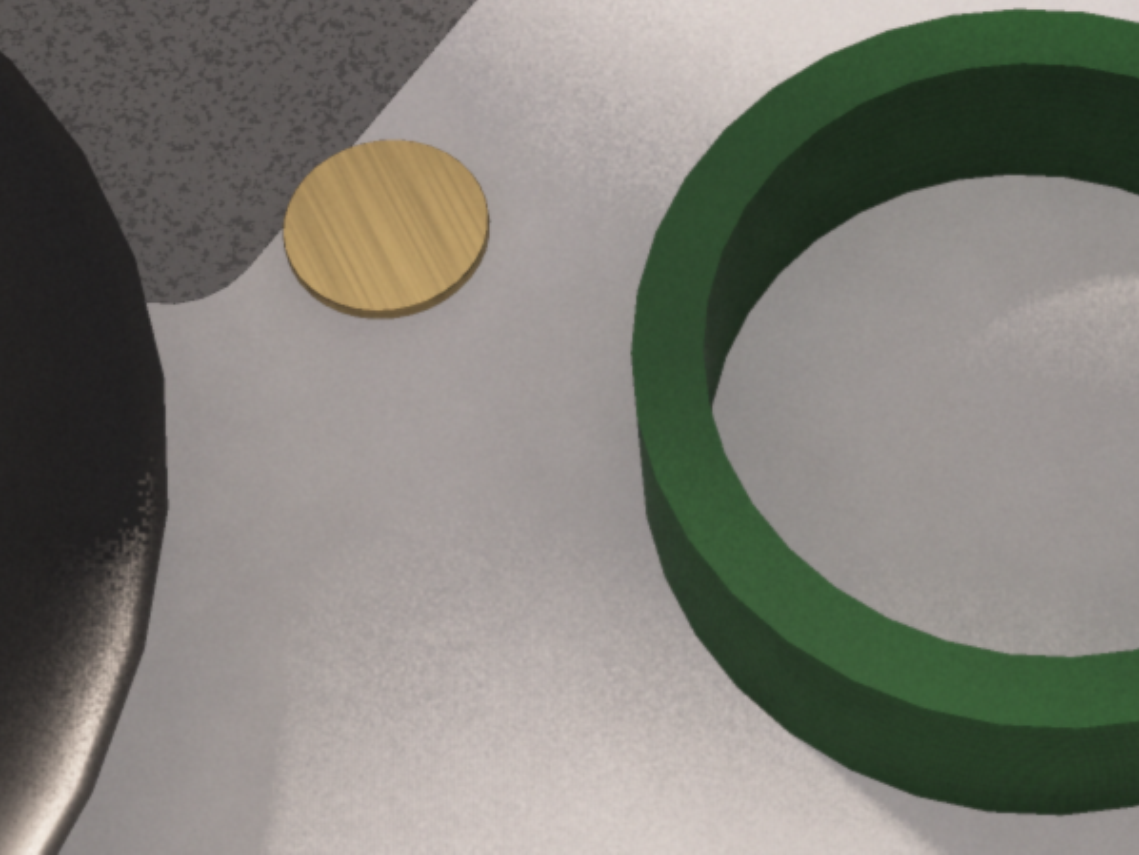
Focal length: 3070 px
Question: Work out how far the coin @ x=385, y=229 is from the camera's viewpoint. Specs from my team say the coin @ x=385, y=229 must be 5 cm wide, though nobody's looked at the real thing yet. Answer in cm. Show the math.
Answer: True size ≈ 2.5 cm
Edges: (288, 262), (485, 196)
Size in the image = √((485 − 288)² + (262 − 196)²) = 208 px
Distance from the camera = focal length × true size / size in the image = 3070 × 2.5 / 208 = 36.9 cm
